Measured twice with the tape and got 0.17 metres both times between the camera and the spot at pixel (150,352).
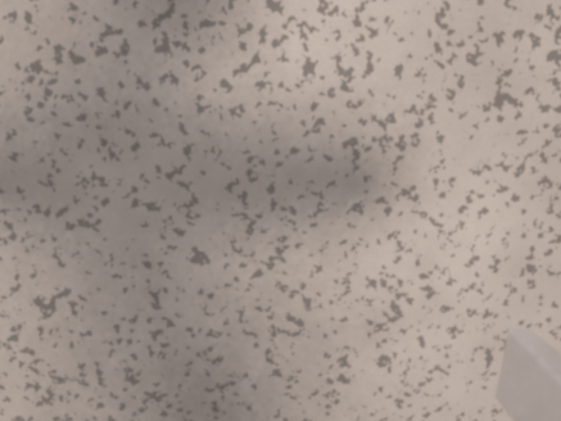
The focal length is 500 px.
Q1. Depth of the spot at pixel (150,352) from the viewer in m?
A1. It's 0.17 metres.

